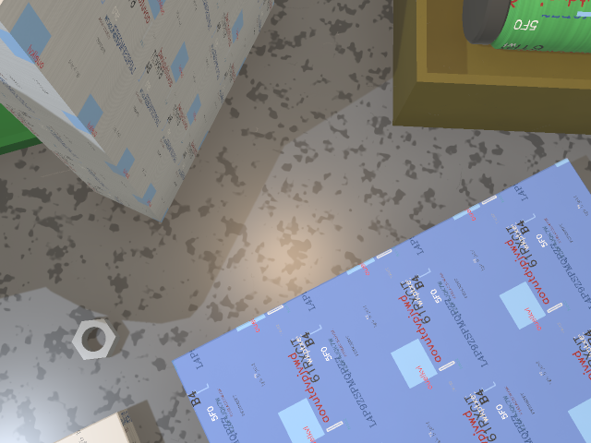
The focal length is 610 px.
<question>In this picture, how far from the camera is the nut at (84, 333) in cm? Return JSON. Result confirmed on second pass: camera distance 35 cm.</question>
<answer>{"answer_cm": 35}</answer>
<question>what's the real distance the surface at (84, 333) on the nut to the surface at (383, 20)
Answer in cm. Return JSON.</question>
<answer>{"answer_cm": 27.8}</answer>
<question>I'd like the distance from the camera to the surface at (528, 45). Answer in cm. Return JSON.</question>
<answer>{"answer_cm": 37.5}</answer>
